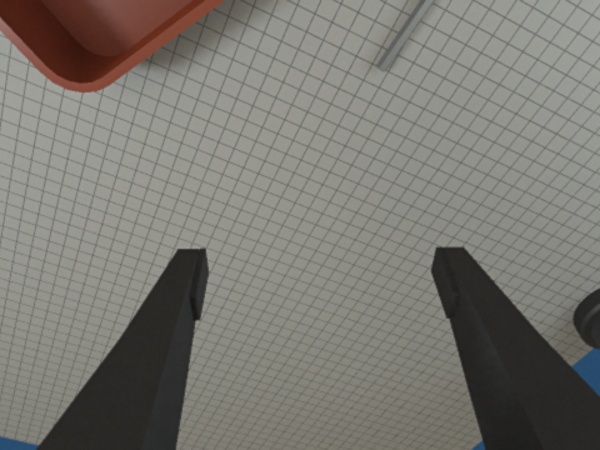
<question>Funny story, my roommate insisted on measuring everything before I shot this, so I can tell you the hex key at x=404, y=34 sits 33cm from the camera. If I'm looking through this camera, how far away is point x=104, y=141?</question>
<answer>The camera is 38.1cm from point x=104, y=141.</answer>
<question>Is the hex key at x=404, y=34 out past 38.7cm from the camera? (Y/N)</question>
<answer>N.</answer>
